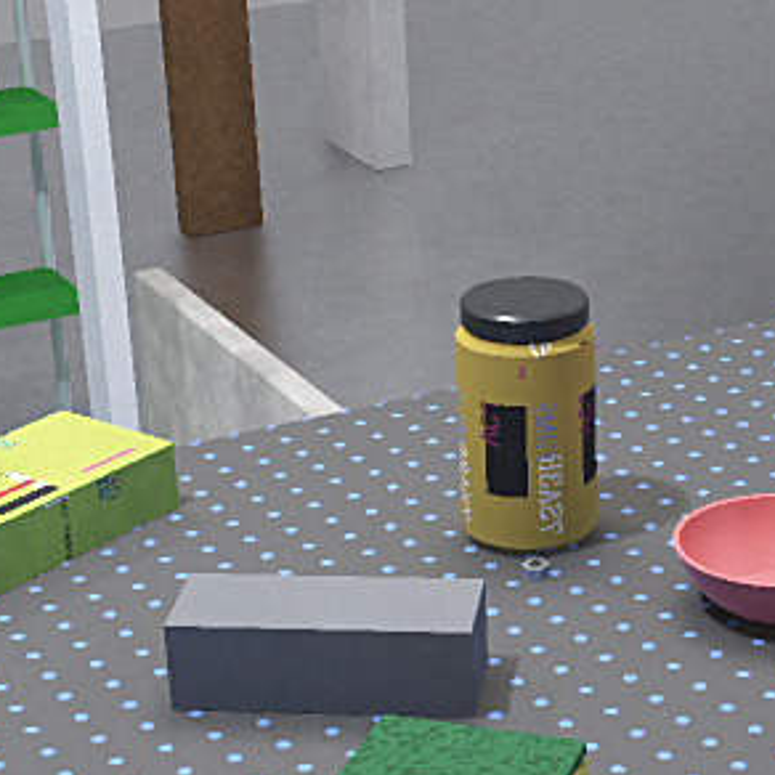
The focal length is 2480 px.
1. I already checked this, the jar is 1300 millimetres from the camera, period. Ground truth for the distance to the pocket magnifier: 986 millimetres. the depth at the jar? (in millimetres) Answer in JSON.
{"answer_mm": 1300}
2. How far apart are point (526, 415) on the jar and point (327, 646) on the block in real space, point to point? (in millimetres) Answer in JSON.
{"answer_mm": 200}
